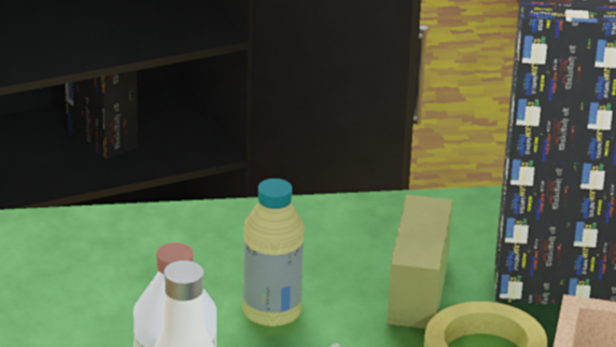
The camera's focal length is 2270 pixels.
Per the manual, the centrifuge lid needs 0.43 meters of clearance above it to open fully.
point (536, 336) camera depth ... 2.04 meters
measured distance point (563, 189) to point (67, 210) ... 0.5 meters
